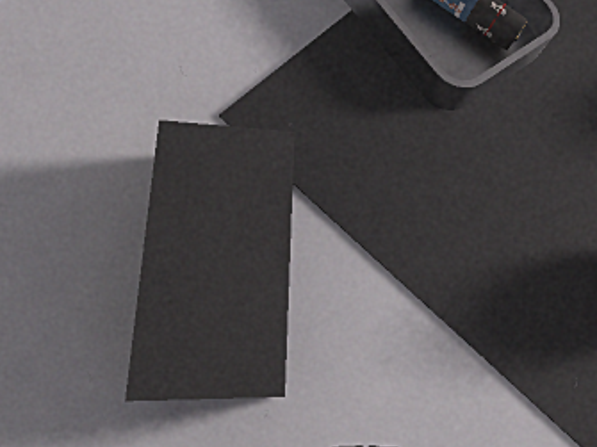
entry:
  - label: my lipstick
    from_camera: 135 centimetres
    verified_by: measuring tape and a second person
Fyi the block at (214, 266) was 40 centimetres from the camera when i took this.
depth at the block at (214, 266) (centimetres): 40
